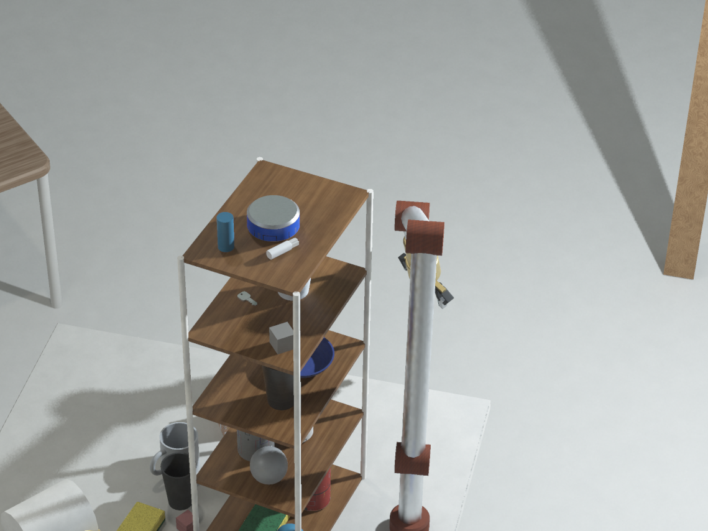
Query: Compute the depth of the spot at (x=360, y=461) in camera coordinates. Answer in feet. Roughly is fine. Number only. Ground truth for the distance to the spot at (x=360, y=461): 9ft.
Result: 9
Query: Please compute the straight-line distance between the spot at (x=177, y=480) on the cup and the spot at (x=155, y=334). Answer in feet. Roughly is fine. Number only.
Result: 4
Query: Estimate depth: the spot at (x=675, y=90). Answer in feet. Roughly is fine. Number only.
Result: 14
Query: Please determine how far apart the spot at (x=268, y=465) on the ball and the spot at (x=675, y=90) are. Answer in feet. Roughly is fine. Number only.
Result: 7
